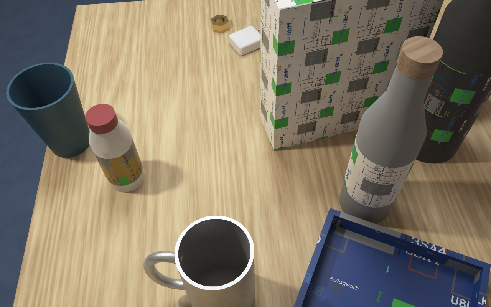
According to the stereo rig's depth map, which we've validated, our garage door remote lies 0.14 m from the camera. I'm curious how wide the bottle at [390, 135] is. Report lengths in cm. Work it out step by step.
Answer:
Depth ≈ 41.4 cm
Edges: (361, 116), (425, 139)
Size in the image = sqrt((425 - 361)^2 + (139 - 116)^2) = 68 px
Focal length ≈ 460 px
True size = depth * size in the image / focal length = 41.4 * 68 / 460 = 6.1 cm
